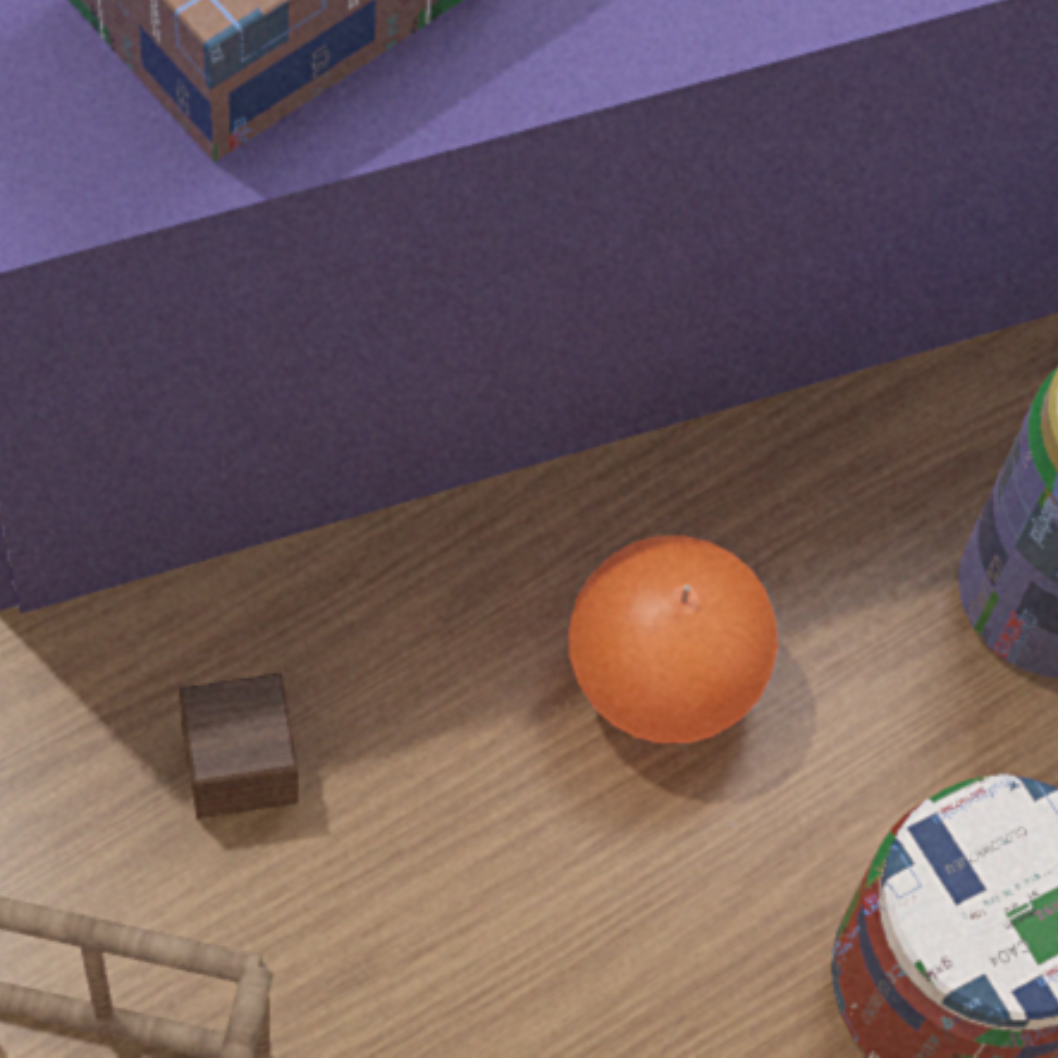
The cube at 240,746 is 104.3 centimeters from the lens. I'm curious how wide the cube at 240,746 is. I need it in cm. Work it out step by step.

Depth = 104.3 cm (from the question)
Opposite edges: (188, 753), (292, 737)
Size in the image = √((292 - 188)² + (753 - 737)²) = 105 px
Focal length ≈ 3050 px
Actual size = depth × size in the image / focal length = 104.3 × 105 / 3050 = 3.6 cm
